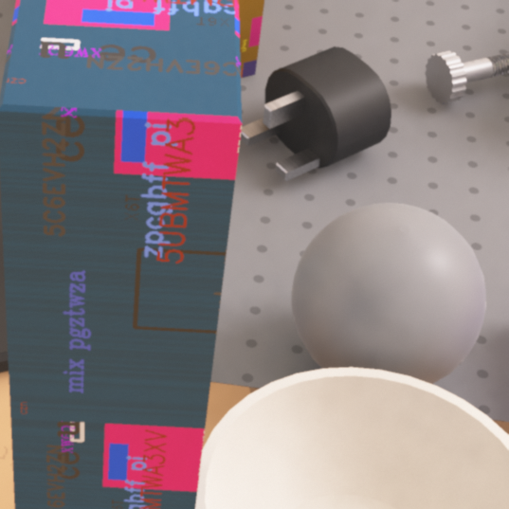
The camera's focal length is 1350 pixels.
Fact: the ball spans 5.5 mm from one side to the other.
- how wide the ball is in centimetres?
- 5.5 mm can't be right. It looks like about 5.5 cm.
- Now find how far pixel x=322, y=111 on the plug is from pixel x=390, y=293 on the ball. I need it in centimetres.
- about 11 cm
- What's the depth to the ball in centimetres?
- about 37.5 cm
